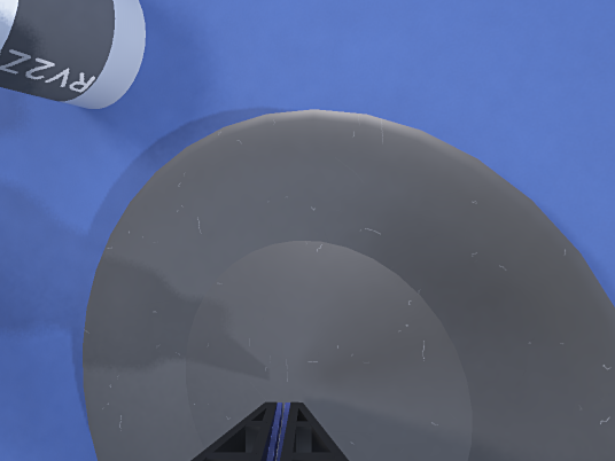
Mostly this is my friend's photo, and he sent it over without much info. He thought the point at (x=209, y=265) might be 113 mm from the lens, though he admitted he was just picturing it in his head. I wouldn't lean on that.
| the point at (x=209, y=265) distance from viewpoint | 157 mm |
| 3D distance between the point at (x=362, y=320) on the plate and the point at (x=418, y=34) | 91 mm |
